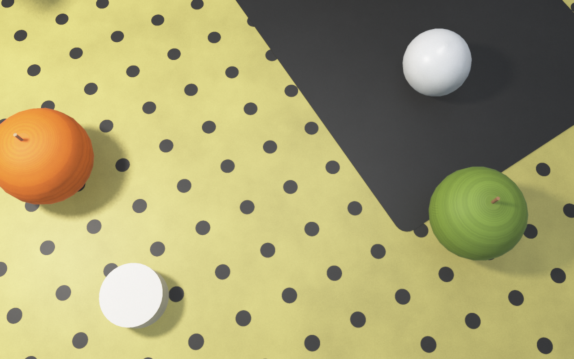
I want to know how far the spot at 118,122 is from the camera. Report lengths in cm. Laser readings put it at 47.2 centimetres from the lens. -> 47.2 centimetres
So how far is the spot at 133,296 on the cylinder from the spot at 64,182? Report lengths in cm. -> ~10.1 centimetres
